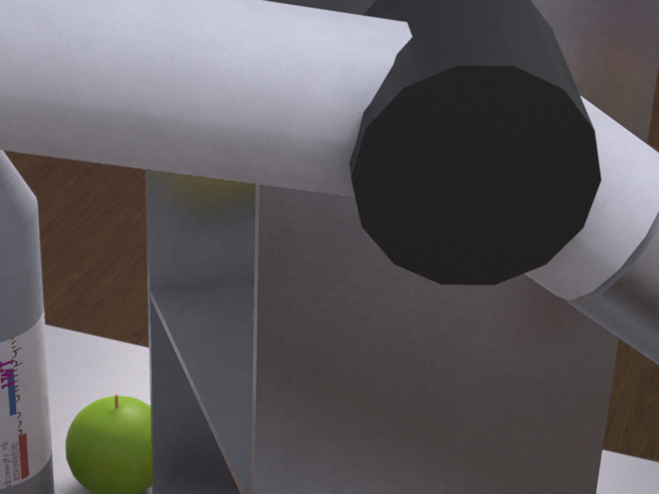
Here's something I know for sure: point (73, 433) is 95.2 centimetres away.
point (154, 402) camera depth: 86.2 centimetres
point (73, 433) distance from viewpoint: 95.2 centimetres
